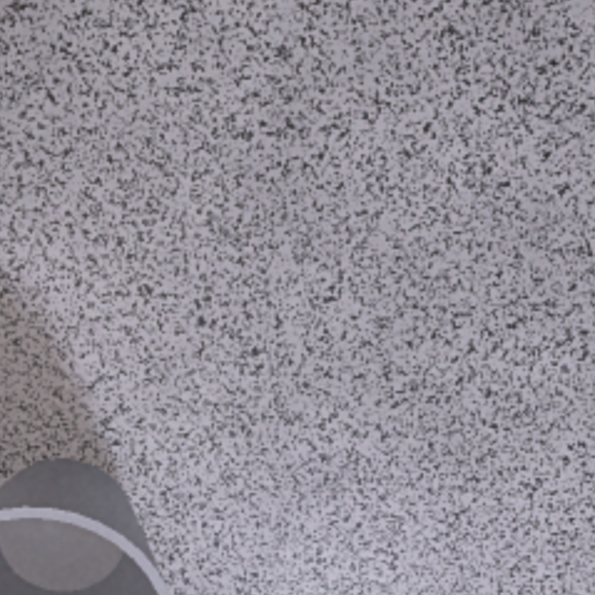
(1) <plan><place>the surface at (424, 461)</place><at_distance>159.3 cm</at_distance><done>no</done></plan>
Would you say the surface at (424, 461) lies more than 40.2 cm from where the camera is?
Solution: No.
